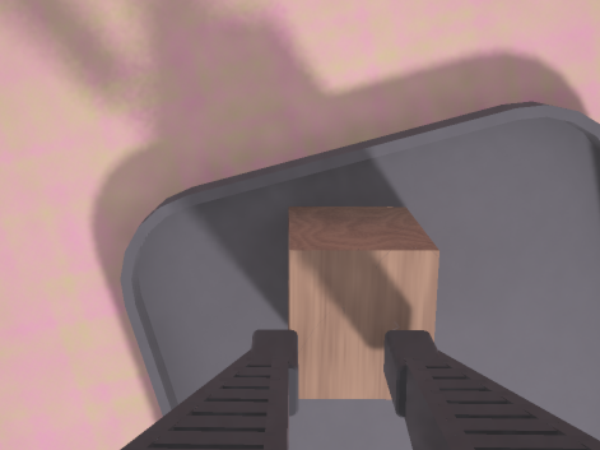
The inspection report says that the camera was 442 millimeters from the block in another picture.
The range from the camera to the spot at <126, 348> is 185 millimeters.
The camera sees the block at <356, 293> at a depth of 139 millimeters.
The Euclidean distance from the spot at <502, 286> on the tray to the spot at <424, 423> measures 84 millimeters.
